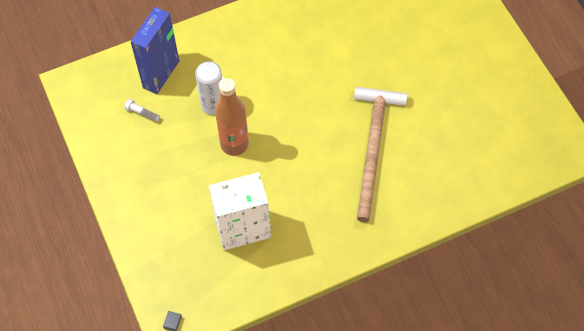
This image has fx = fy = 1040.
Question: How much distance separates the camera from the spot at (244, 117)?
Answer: 2.06 m from the camera.

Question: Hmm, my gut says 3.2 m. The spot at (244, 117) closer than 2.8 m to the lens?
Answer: Yes.

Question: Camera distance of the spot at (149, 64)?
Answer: The spot at (149, 64) sits about 2.13 m away.

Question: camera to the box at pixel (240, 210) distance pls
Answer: I'd say 1.92 m.

